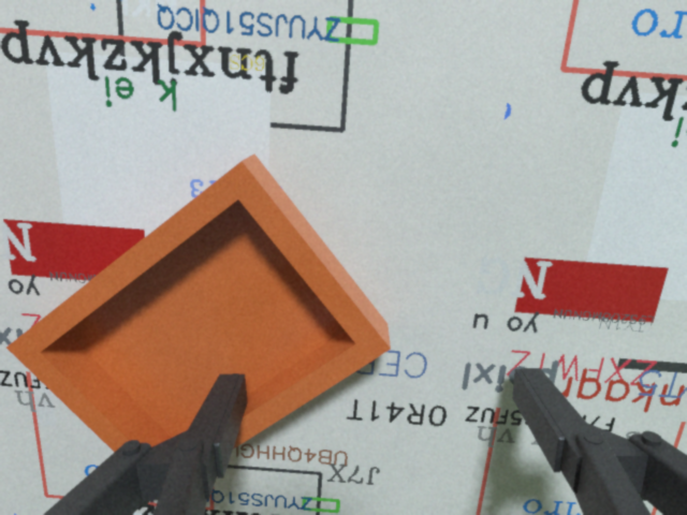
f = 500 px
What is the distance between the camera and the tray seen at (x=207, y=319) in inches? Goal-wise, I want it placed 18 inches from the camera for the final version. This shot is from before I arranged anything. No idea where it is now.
roughly 6.8 inches

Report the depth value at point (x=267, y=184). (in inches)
roughly 5.9 inches

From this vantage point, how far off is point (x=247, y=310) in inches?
roughly 6.7 inches

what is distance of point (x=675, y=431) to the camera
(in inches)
roughly 7.3 inches

